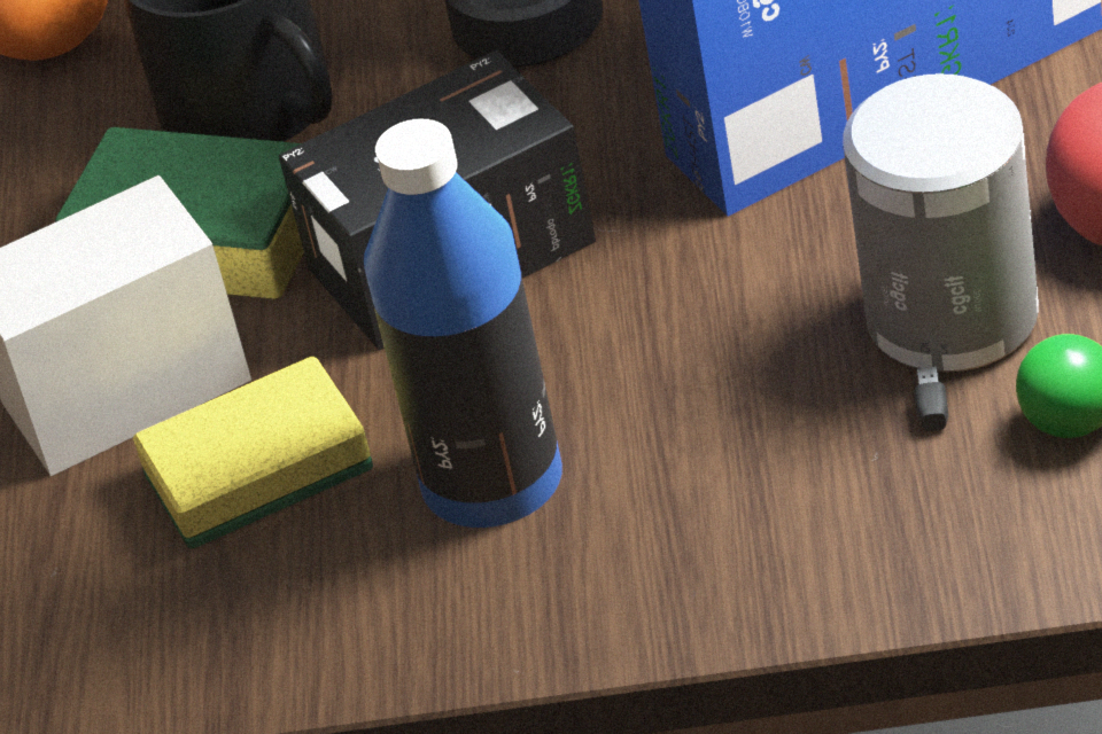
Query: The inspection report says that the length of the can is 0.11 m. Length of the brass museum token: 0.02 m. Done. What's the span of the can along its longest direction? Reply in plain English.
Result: From what you told me, 0.11 m.
